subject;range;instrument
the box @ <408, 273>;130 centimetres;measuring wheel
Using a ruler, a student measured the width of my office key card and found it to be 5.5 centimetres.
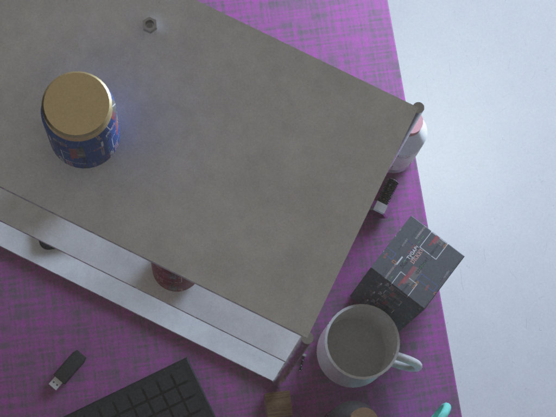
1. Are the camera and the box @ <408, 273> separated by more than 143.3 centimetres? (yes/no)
no
